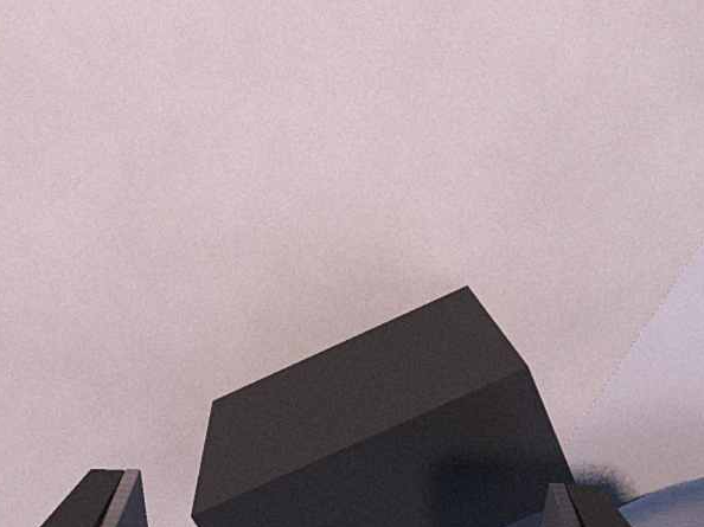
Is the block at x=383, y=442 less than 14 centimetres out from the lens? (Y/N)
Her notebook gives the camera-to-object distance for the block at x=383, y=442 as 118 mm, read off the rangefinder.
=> Y.
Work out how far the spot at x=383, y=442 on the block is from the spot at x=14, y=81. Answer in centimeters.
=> About 9.8 centimetres.
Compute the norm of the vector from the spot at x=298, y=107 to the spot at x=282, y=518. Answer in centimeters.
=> About 7.9 centimetres.
